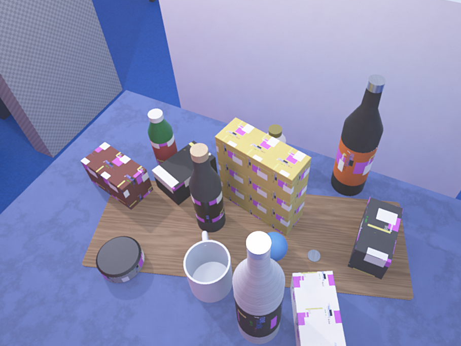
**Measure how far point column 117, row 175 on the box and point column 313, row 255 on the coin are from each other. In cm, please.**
Roughly 43.6 cm

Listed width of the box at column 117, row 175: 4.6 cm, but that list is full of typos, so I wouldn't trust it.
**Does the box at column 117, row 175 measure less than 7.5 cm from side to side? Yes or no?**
No

